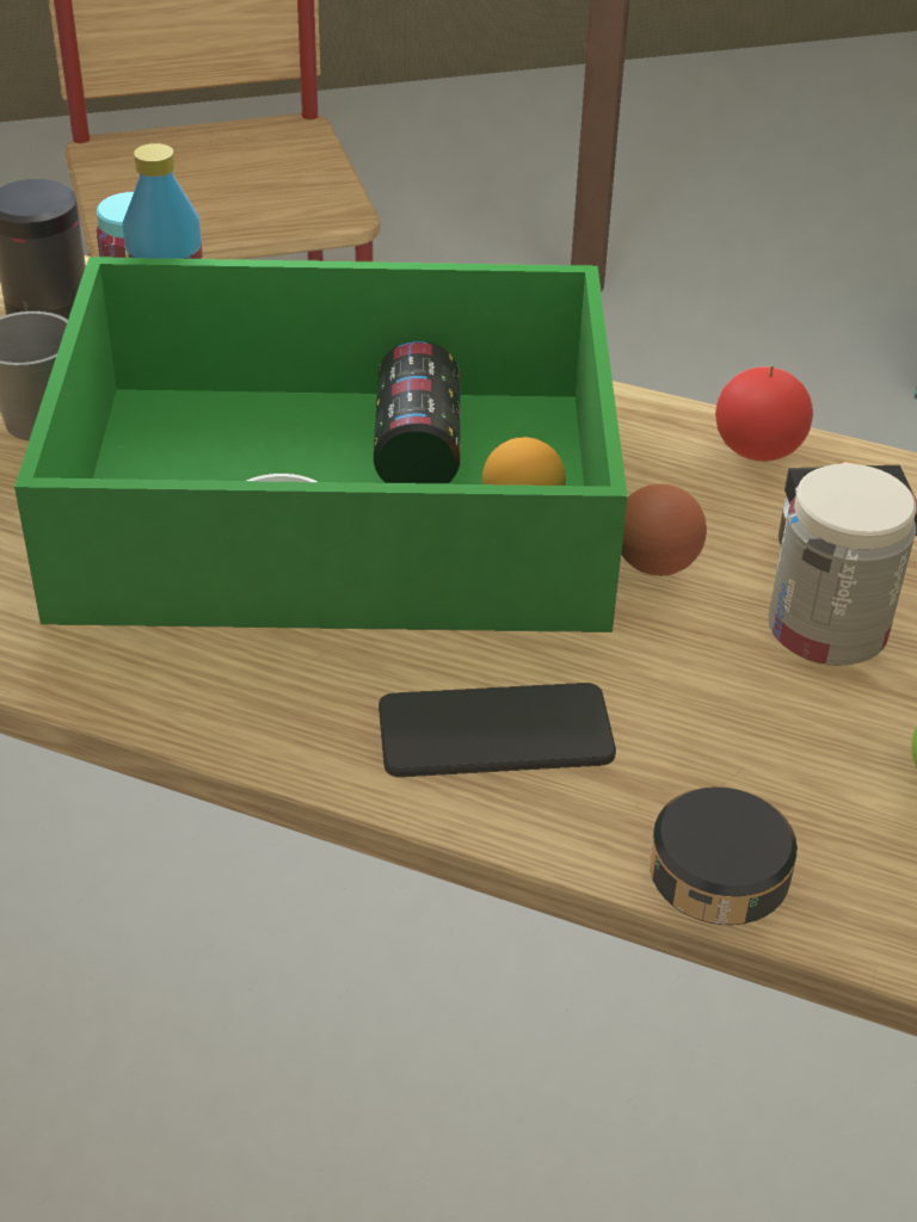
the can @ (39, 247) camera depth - 140.4 cm.
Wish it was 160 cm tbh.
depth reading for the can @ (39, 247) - 140.4 cm.
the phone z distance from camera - 109.2 cm.
